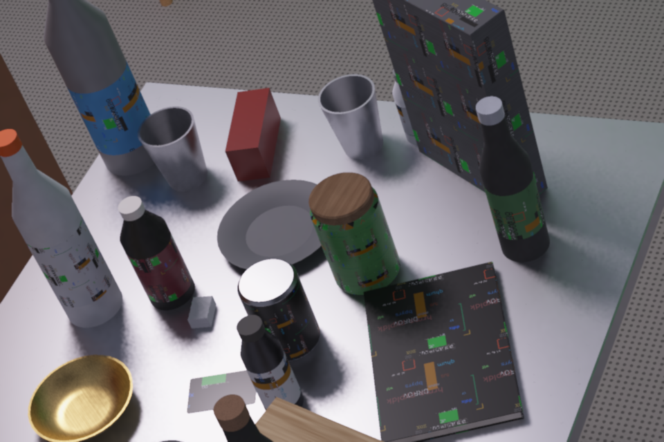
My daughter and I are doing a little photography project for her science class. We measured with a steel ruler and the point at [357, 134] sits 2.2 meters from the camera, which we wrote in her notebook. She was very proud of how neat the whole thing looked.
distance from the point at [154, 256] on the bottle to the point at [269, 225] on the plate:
0.2 meters
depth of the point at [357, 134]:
2.2 meters
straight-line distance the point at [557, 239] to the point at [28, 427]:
0.7 meters
